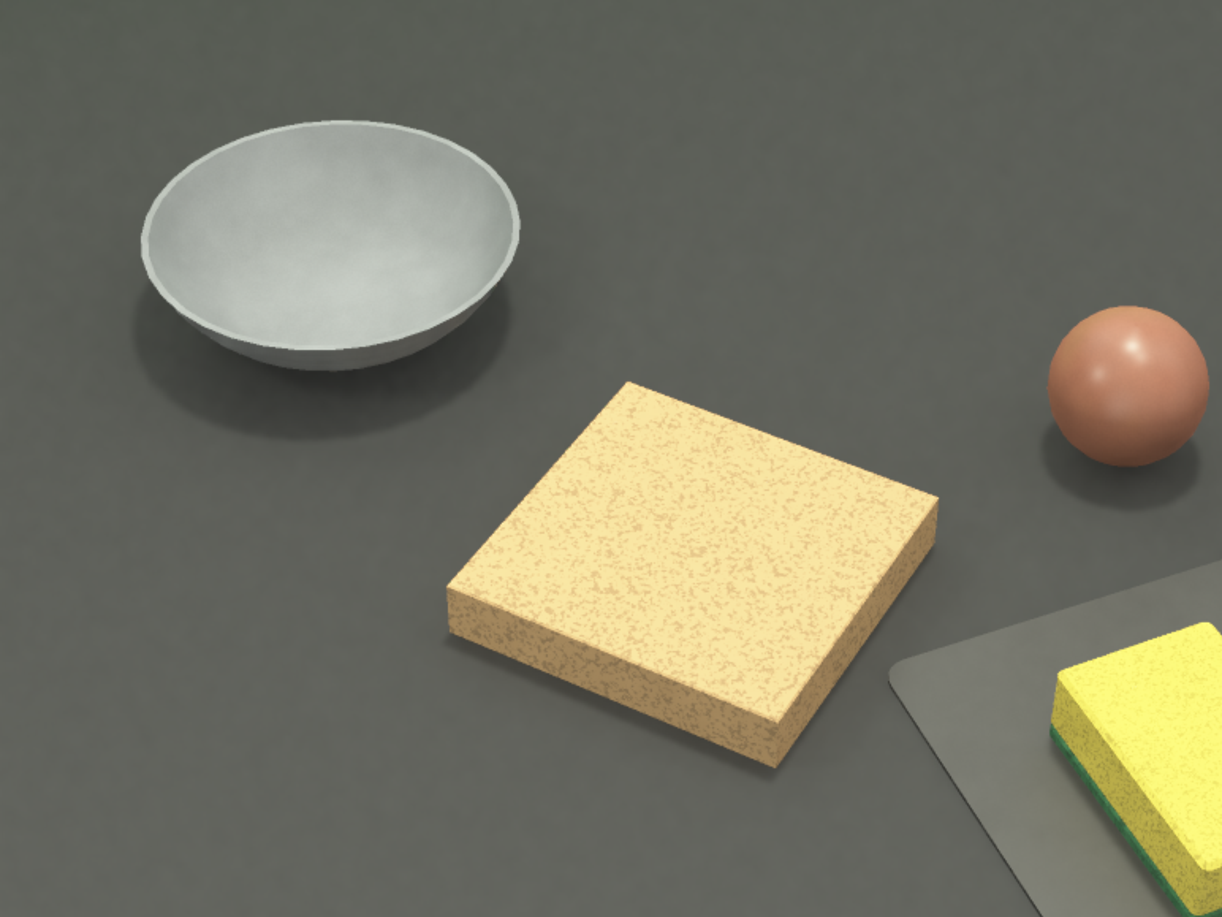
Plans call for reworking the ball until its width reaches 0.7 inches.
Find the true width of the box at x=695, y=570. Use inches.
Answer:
5.8 inches
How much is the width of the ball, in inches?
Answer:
2.6 inches
